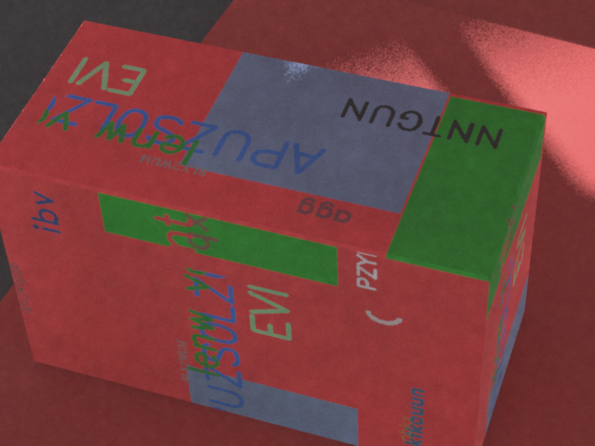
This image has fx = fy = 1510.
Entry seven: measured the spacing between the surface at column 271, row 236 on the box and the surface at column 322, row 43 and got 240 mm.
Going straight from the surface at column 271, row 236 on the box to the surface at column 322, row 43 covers 240 mm.
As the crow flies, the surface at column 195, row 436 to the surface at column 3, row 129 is 211 mm.
